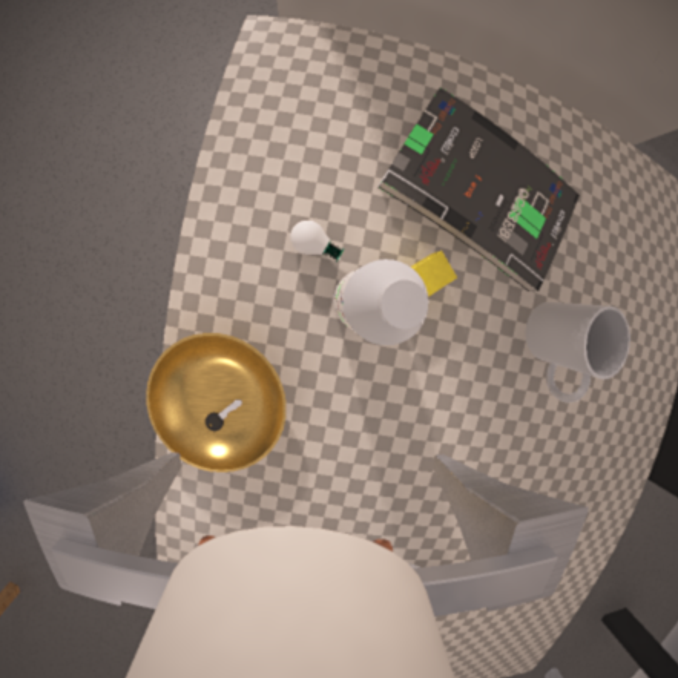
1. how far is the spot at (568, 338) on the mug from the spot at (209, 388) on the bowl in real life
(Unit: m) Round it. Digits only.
0.38
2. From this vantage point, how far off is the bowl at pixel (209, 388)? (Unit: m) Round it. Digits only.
0.38
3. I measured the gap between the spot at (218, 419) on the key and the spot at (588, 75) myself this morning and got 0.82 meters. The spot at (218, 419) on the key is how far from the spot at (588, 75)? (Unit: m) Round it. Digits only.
0.82
